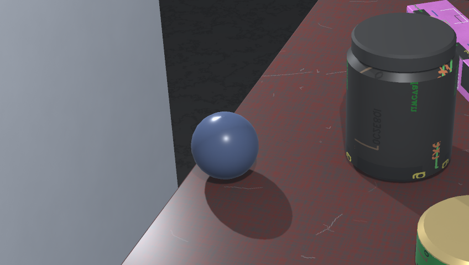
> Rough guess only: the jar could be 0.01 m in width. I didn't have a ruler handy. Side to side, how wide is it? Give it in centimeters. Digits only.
8.4
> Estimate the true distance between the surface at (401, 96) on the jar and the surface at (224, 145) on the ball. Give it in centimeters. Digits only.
14.1
